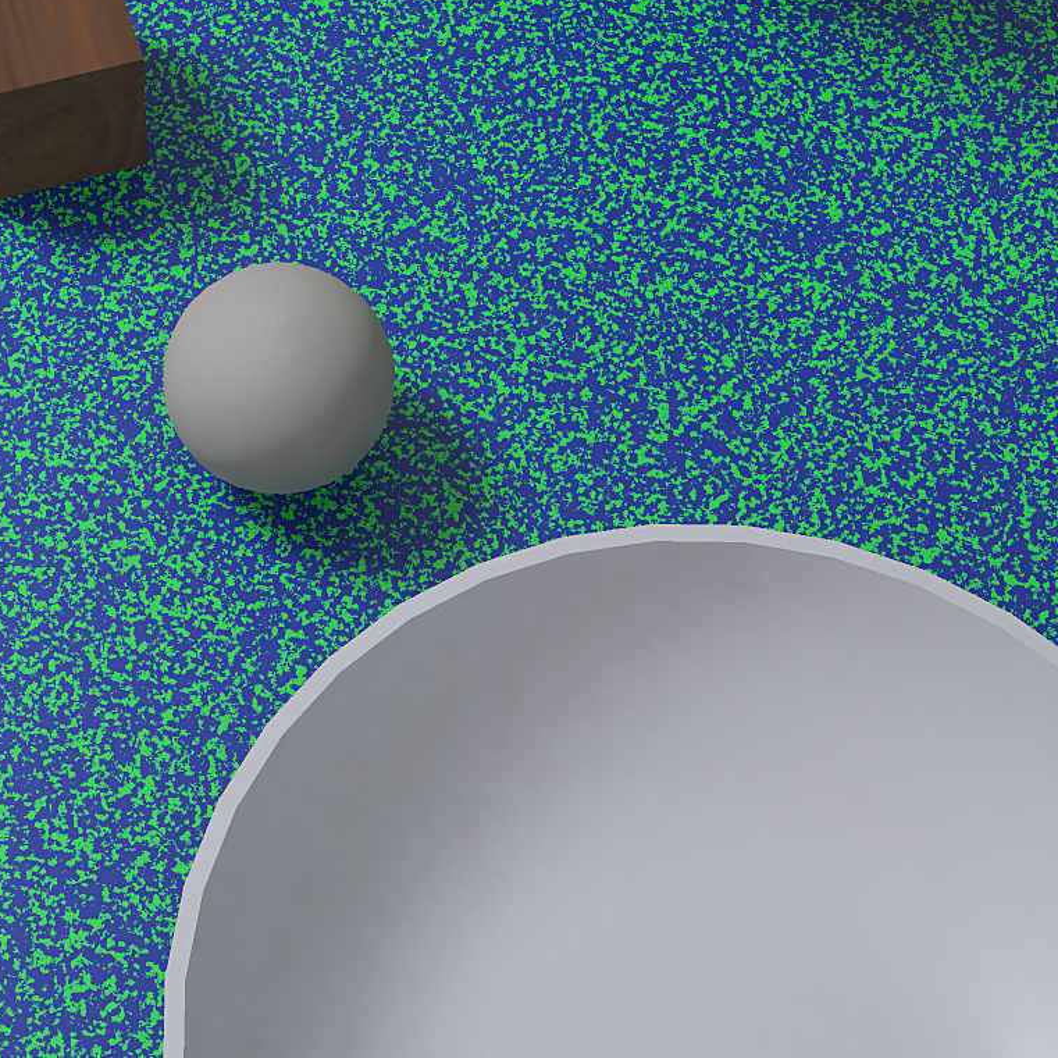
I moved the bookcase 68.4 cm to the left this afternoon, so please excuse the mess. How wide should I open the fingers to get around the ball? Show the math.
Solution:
Depth: about 49.5 cm
Edges: (163, 377), (394, 377)
Apparent span = 394 - 163 = 231 px
Focal length: about 2940 px
Actual span = depth * apparent span / focal length = 49.5 * 231 / 2940 = 3.9 cm
